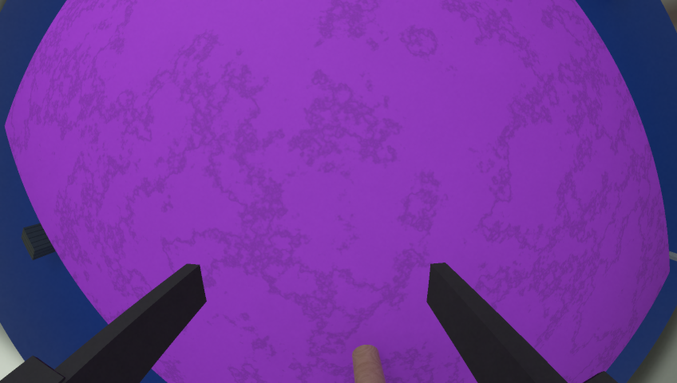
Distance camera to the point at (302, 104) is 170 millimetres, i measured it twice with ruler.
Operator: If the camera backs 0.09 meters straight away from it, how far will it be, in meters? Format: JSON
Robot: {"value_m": 0.26}
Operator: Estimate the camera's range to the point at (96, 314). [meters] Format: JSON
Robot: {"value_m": 0.939}
